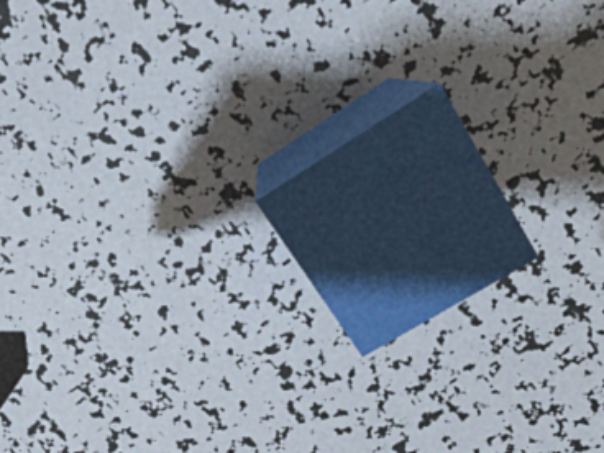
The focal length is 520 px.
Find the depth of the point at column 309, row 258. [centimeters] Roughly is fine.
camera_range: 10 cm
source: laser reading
10 cm

